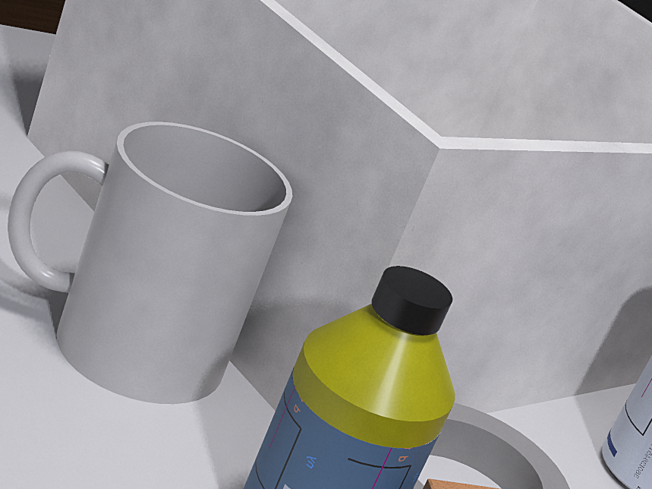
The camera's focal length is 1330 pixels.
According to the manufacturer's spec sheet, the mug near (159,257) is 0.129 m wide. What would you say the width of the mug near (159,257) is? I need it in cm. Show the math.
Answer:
Real span = 12.9 cm (your figure)
Answer: 12.9 cm
